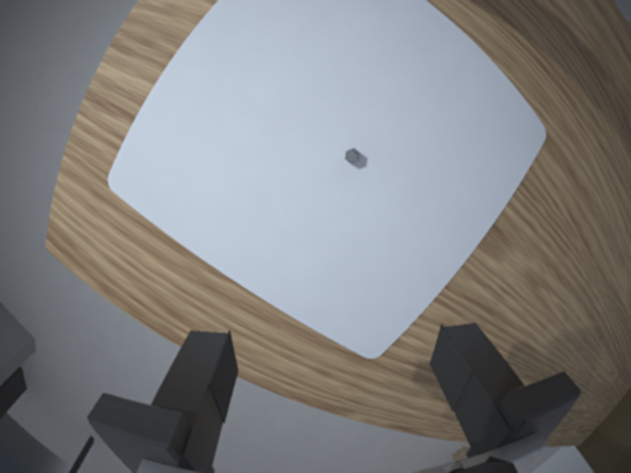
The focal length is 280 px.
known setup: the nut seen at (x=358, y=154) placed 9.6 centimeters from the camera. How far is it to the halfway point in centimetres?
4.8 cm
